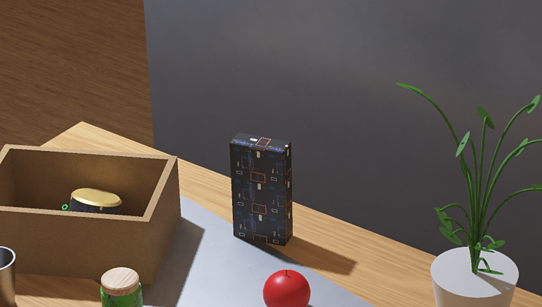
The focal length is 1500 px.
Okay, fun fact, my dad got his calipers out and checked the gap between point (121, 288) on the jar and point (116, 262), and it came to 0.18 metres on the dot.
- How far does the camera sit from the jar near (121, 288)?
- 2.21 metres.
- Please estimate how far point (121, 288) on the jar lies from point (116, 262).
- 0.18 metres.
